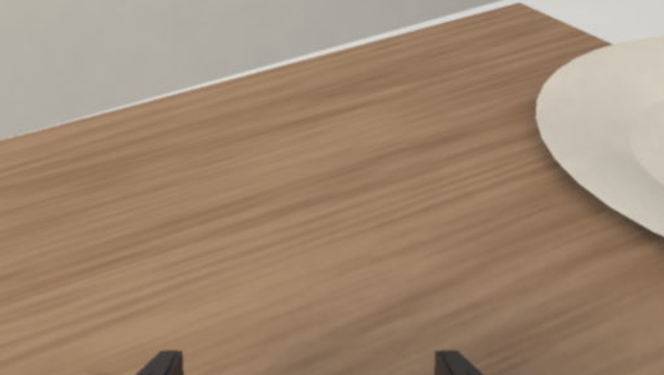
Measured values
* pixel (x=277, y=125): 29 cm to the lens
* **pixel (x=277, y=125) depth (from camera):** 29 cm
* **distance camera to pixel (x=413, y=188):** 24.4 cm
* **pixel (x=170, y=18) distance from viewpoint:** 61.8 cm
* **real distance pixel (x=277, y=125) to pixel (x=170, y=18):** 38.8 cm
